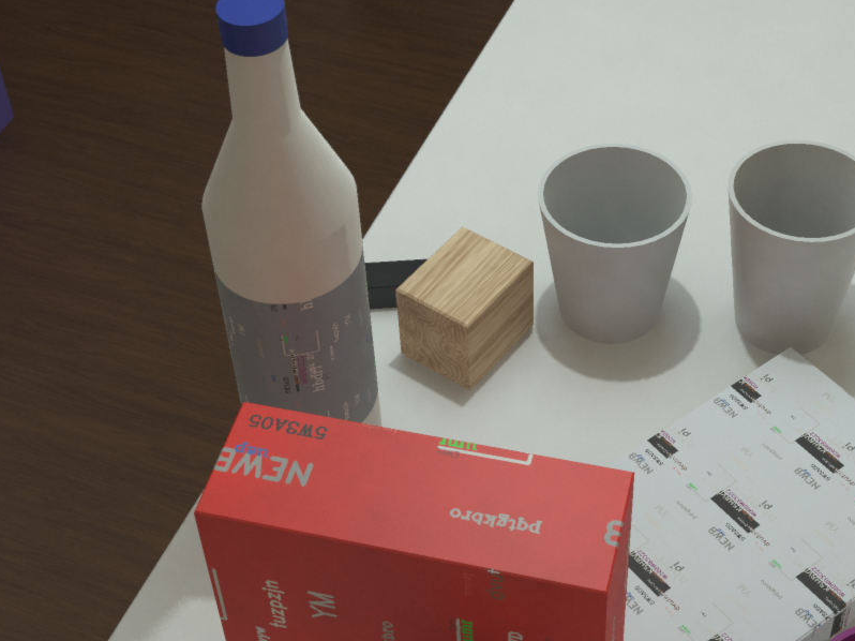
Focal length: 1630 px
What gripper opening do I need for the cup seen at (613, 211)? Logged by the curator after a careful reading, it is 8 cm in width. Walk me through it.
Actual size ≈ 8.0 cm (your figure)
No estimate is needed, so the answer is 8.0 cm.
